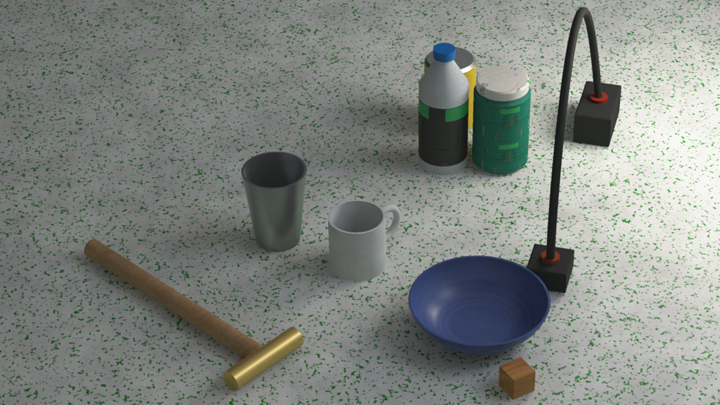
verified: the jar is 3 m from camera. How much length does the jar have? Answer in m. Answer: It's 0.2 m long.
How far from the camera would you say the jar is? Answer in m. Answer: It's 3 m.
